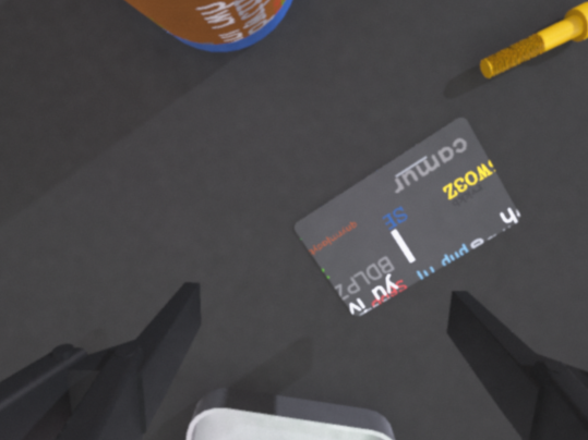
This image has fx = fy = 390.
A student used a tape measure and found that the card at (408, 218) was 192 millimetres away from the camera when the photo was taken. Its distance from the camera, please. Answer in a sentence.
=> The depth is 192 millimetres.
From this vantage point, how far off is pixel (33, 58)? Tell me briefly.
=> 177 millimetres from the camera.
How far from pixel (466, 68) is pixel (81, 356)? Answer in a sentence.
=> I get 186 millimetres.
